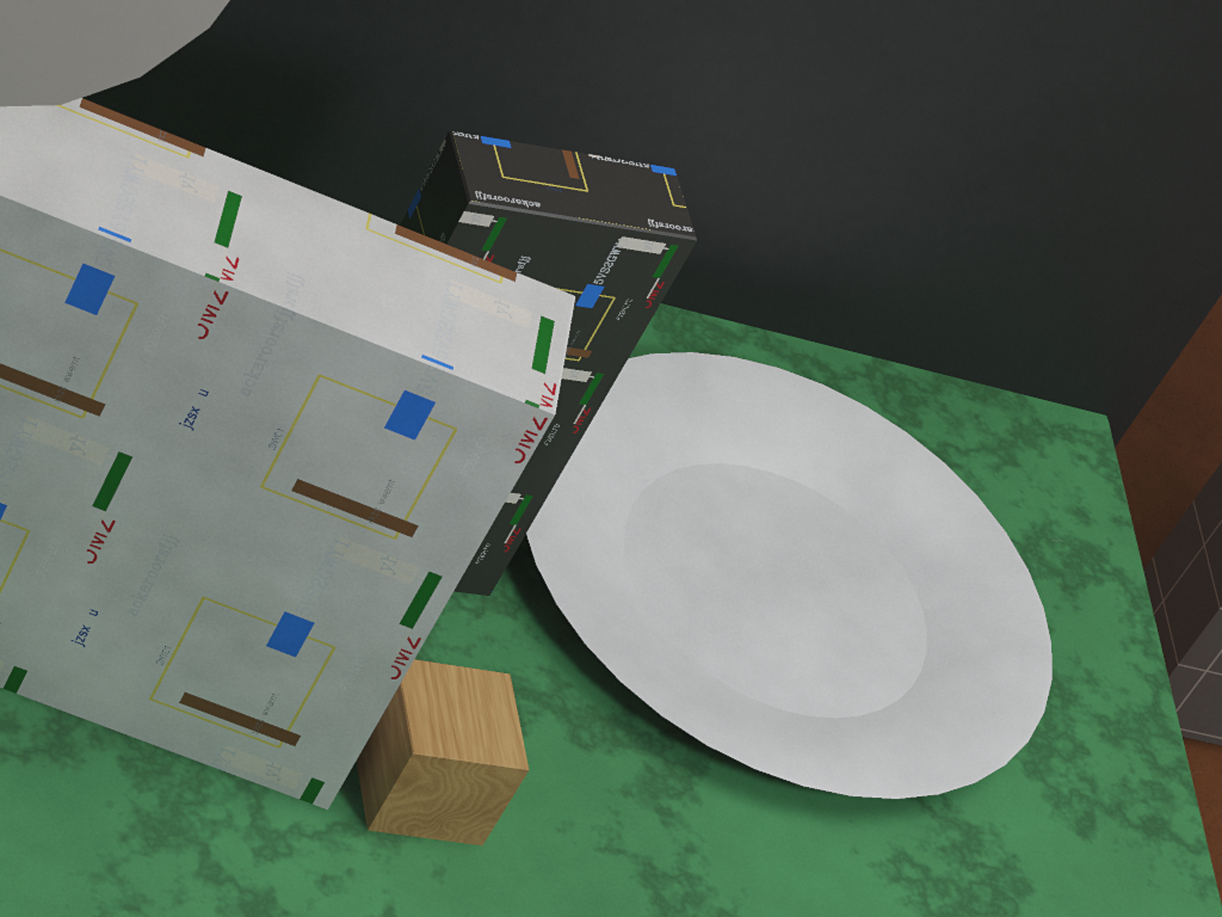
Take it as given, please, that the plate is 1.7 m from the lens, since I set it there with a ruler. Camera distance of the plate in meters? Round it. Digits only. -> 1.7
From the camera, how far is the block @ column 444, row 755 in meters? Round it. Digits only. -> 1.5
